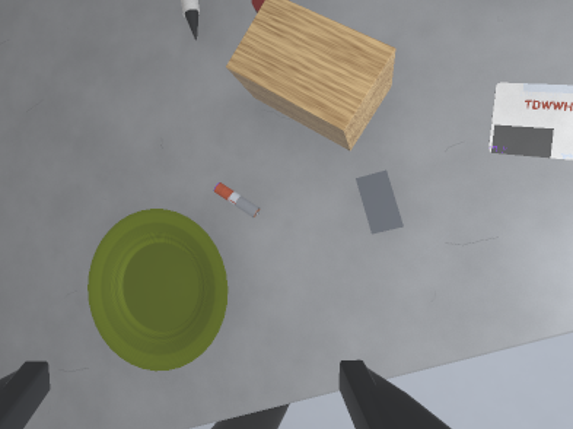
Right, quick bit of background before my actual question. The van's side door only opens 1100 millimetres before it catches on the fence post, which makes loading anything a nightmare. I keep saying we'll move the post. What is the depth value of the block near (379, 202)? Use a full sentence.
The scene depth at the block near (379, 202) is 323 millimetres.
